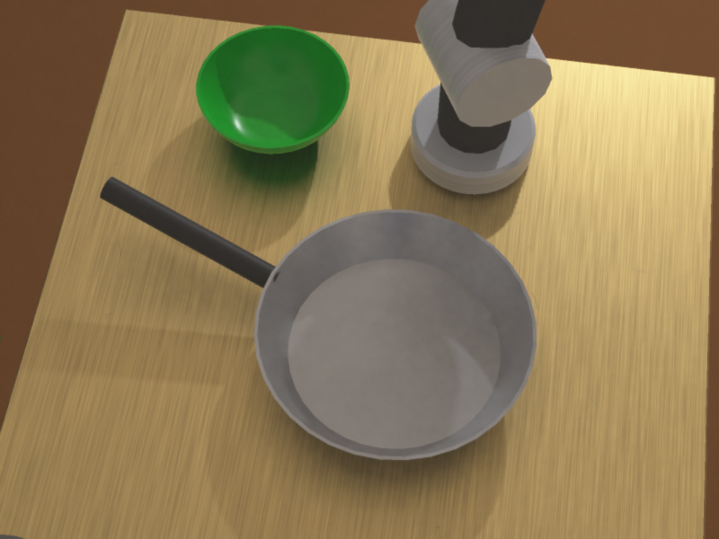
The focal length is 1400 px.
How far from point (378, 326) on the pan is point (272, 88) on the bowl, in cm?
Roughly 28.1 cm in a straight line.
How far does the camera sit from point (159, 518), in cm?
Roughly 115.3 cm.
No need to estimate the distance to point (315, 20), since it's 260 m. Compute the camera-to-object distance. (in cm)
Roughly 257.5 cm. The 260 m figure must have the wrong number or unit.
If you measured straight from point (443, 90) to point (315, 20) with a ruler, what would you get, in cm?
roughly 136.7 cm
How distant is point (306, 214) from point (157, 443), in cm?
25.9 cm
